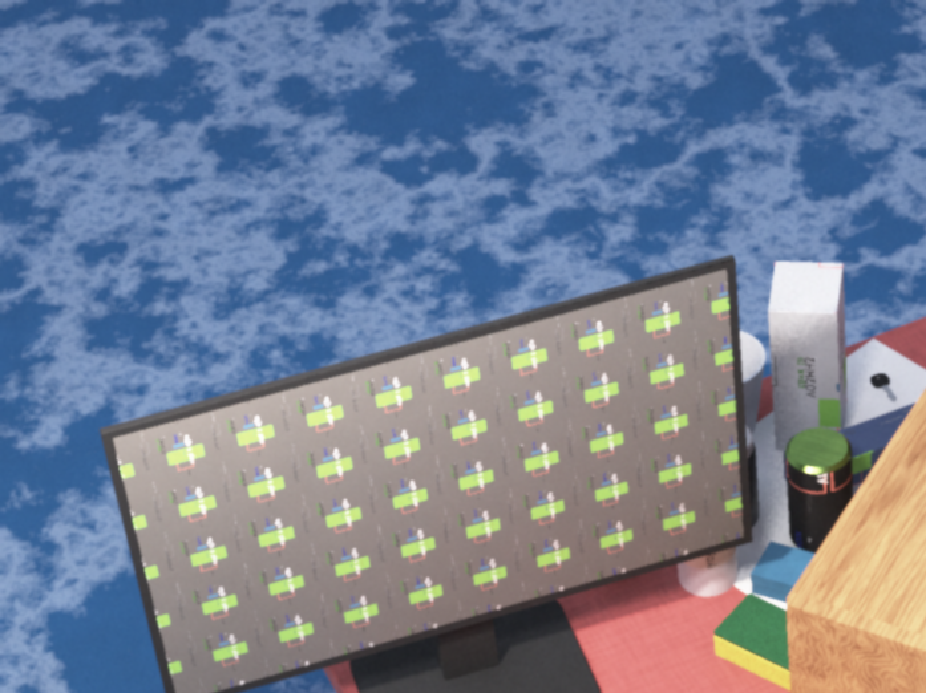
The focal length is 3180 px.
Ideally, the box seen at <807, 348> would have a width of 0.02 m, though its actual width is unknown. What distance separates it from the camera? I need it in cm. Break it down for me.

Physical size ≈ 7.6 cm
Endpoints: (771, 356), (845, 353)
Size in the image = √((845 − 771)² + (356 − 353)²) = 74 px
Distance from the camera = focal length × physical size ÷ size in the image = 3180 × 7.6 ÷ 74 = 326.6 cm
